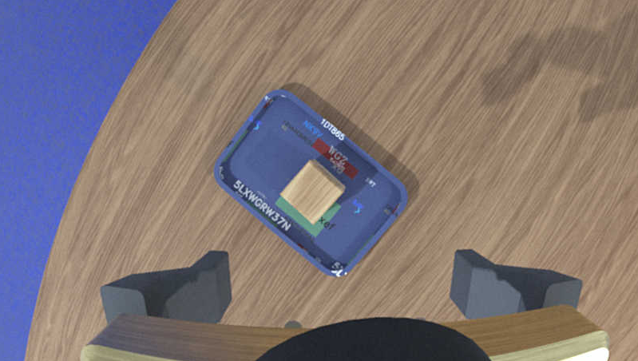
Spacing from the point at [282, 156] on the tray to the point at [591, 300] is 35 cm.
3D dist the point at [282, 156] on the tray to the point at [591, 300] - 35 cm
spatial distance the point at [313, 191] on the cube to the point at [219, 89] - 13 cm
